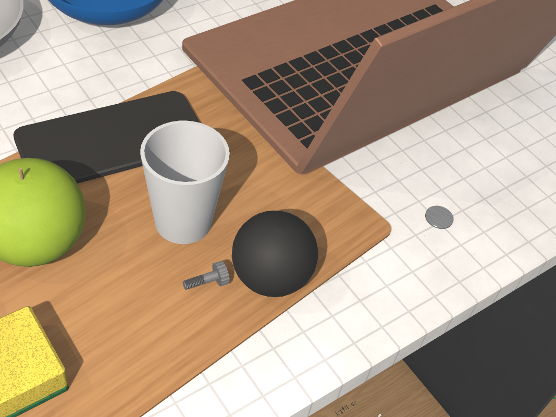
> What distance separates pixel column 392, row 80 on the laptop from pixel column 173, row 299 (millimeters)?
approx. 242 mm
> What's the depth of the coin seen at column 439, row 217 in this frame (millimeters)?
approx. 693 mm
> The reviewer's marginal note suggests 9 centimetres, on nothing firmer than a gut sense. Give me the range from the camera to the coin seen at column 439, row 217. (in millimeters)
approx. 693 mm
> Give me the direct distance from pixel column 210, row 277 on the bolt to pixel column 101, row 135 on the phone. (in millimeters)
approx. 181 mm
